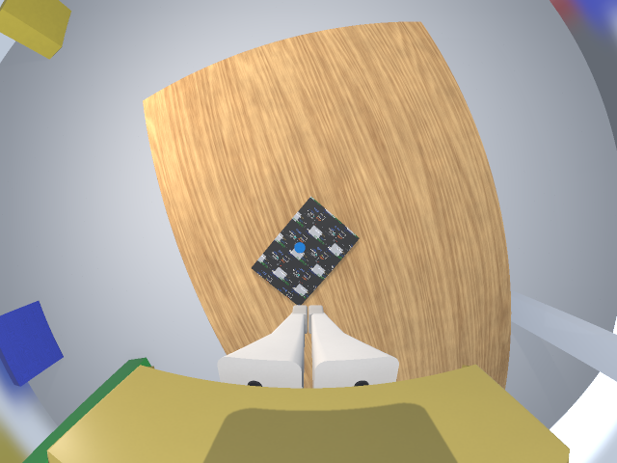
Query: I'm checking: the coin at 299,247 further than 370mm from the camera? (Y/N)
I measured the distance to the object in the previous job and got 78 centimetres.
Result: Y.
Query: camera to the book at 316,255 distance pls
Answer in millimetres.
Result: The camera is separated from the book at 316,255 by 449mm.
